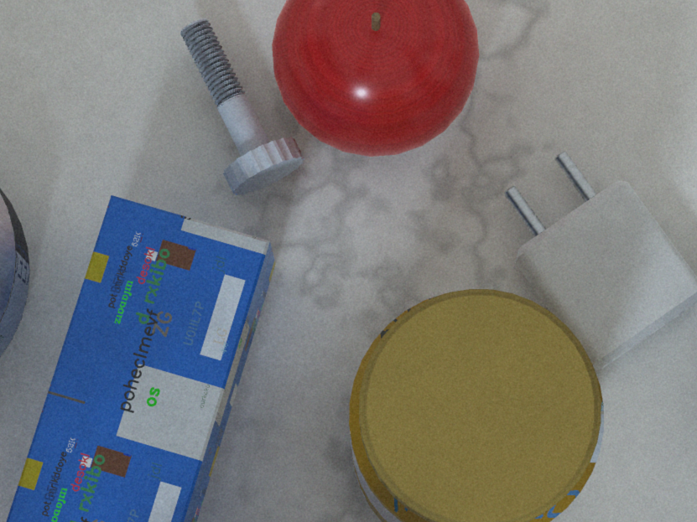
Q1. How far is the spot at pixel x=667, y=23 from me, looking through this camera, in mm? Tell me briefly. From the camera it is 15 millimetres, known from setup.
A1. I think there's been a mix-up: it looks like 674 millimetres, not 15 millimetres.

